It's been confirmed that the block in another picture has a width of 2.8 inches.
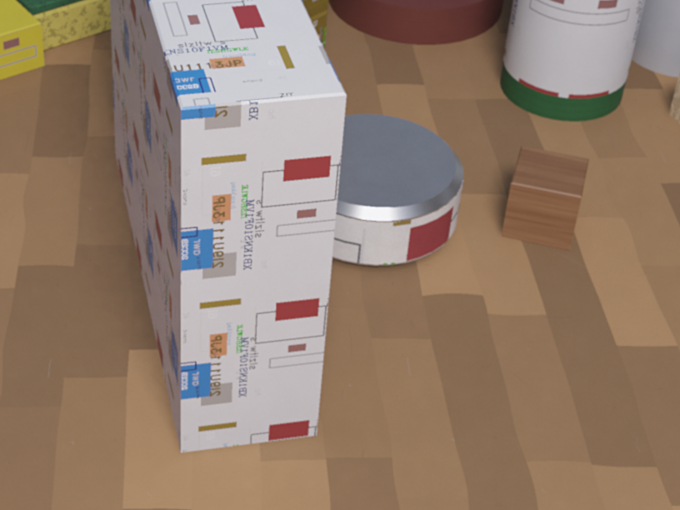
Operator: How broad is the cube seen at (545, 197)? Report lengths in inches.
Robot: around 1.3 inches
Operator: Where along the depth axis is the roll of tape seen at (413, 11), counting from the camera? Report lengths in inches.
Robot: around 31.4 inches
